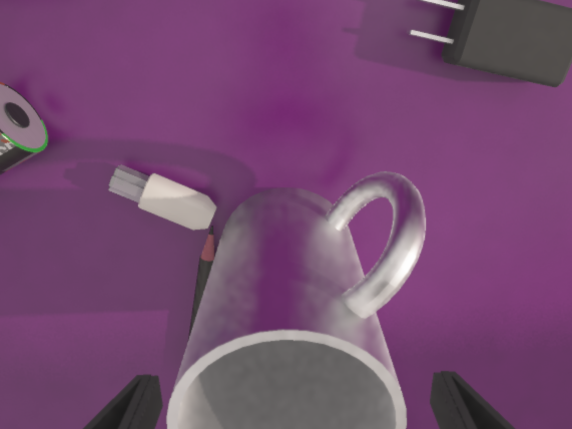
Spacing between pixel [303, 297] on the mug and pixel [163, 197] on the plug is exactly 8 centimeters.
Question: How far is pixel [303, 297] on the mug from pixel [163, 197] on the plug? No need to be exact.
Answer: 8 centimeters

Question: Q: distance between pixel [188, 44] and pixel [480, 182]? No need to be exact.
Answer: about 12 centimeters

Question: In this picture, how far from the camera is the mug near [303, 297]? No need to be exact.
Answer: about 10 centimeters

